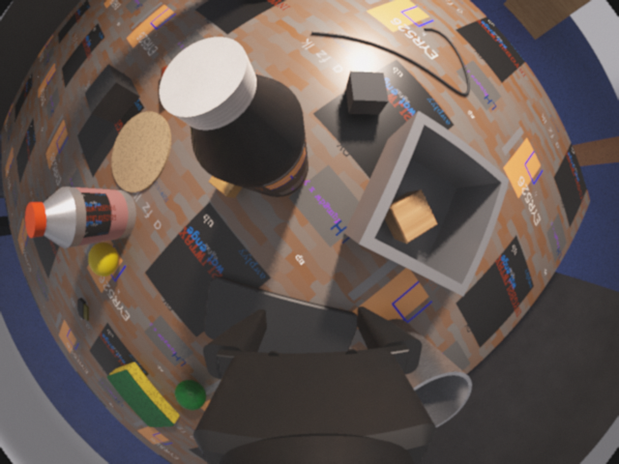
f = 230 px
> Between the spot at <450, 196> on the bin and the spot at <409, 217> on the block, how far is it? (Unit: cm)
7.6
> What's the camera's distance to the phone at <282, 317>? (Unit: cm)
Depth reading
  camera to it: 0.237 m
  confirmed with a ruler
23.7
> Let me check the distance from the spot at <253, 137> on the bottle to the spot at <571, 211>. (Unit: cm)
50.8
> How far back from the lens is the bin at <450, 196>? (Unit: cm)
22.8
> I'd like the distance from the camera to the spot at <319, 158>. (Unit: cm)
23
